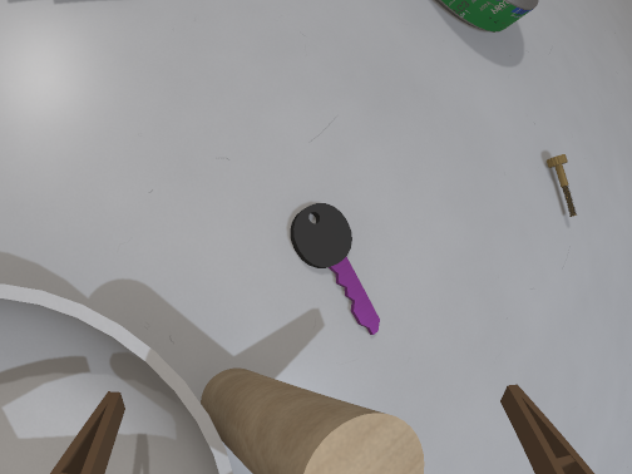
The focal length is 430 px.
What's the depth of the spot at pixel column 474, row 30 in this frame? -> 212 mm.
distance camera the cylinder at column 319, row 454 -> 53 mm.
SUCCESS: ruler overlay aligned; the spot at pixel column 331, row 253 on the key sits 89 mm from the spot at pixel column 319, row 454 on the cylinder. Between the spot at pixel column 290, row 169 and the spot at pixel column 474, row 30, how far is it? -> 154 mm.
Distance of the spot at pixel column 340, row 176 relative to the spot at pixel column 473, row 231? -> 67 mm.
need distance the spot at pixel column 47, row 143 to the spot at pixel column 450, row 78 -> 174 mm.
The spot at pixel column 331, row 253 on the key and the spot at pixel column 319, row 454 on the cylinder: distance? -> 89 mm.
